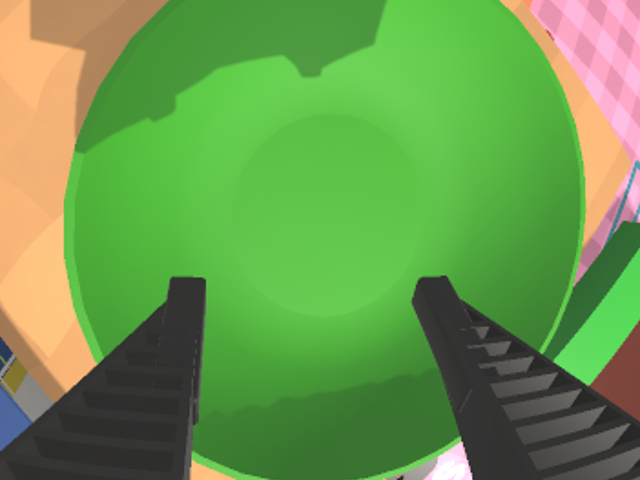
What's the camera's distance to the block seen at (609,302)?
22.1 cm.

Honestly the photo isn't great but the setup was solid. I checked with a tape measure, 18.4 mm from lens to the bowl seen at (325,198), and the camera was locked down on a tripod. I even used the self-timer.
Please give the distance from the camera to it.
Roughly 18.4 cm. The 18.4 mm figure must have the wrong number or unit.

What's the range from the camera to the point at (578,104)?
22.3 cm.

